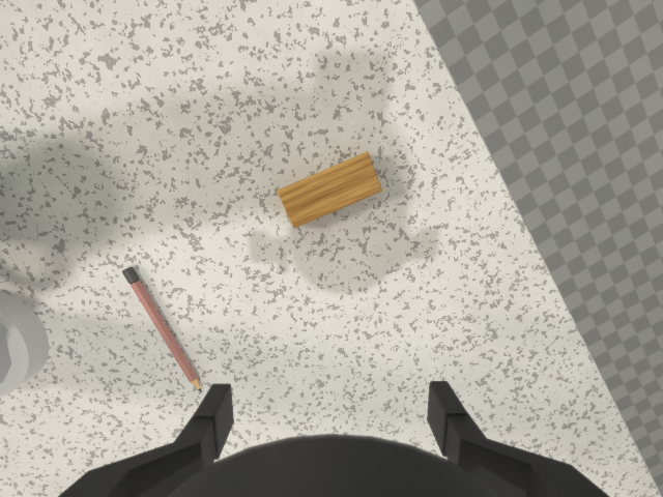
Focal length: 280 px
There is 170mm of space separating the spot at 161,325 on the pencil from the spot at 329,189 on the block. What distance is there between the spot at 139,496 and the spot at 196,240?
166mm.
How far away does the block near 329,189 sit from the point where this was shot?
196mm.
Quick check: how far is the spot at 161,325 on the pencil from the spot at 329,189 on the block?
170mm.
